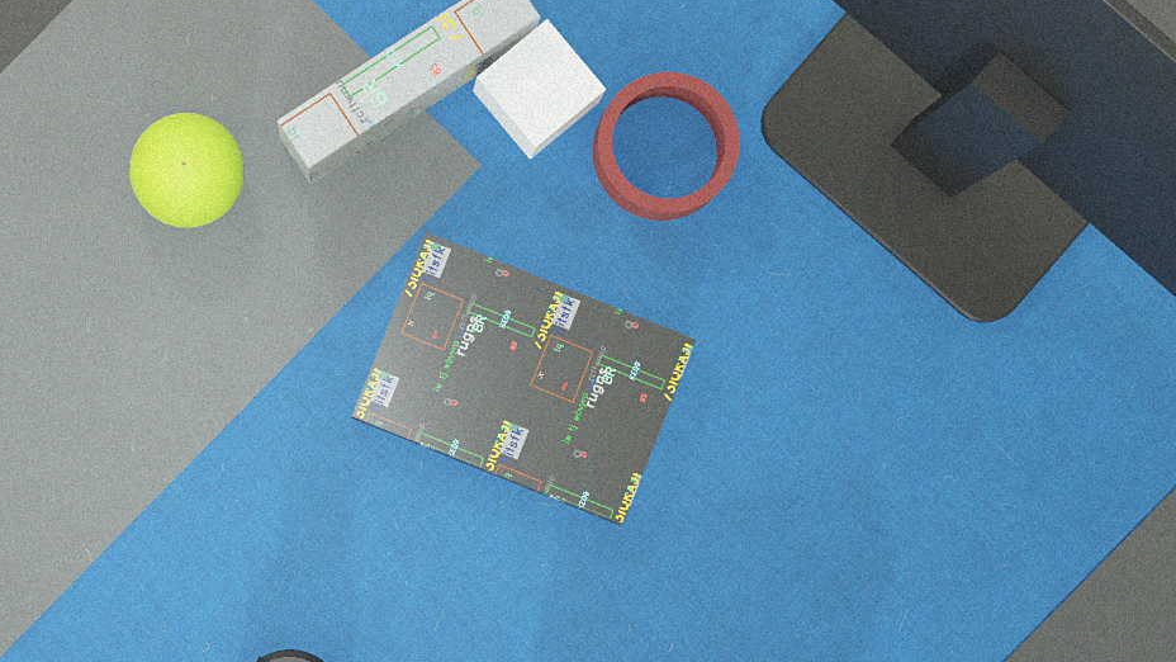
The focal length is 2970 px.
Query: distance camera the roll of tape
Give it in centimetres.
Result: 201 cm
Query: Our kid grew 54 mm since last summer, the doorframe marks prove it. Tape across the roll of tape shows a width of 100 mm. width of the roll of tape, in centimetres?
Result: 10 cm
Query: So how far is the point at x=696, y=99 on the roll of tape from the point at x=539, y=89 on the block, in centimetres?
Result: 11 cm
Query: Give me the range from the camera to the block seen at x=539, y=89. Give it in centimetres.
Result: 197 cm
